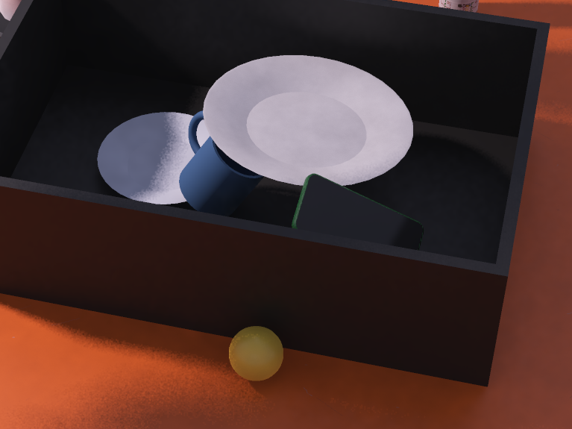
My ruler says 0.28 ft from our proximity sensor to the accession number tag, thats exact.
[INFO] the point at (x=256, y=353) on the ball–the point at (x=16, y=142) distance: 1.4 ft
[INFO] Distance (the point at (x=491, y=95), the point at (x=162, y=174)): 1.3 ft
